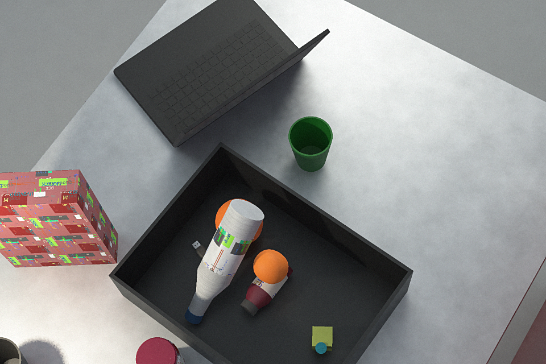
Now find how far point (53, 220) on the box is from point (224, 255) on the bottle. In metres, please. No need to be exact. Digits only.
0.3
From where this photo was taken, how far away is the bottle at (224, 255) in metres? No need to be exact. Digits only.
1.5
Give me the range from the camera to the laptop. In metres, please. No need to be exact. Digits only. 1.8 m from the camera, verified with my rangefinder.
1.8
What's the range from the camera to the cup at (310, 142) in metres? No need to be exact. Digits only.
1.7
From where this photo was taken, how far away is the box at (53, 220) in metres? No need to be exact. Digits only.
1.5
